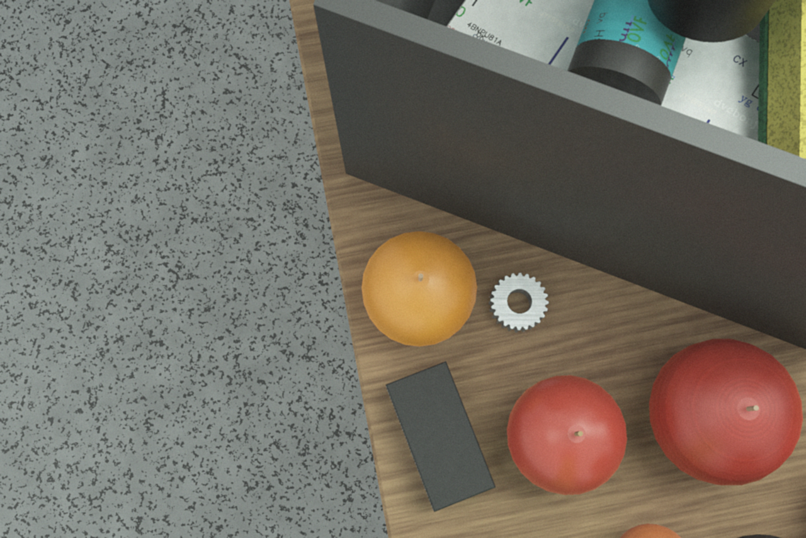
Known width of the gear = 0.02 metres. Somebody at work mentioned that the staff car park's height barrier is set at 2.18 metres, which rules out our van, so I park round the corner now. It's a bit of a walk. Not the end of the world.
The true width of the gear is 0.02 metres.
